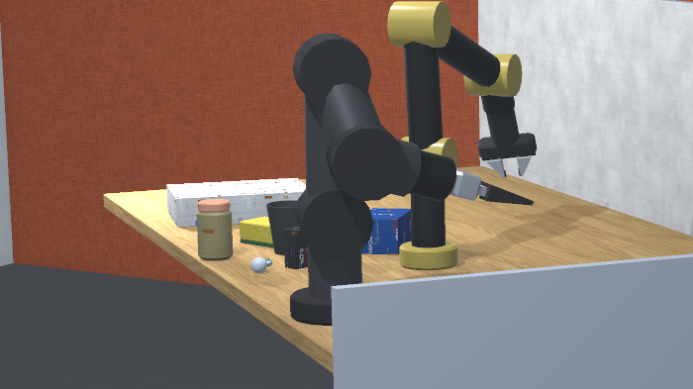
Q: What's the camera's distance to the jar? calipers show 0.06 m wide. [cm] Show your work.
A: Actual size ≈ 6.0 cm, as given
Edge pixels: (197, 230), (232, 230)
Size in pixels = 232 − 197 = 35 px
Focal length ≈ 1980 px
Depth = focal length × actual size ÷ size in pixels = 1980 × 6.0 ÷ 35 = 339.4 cm
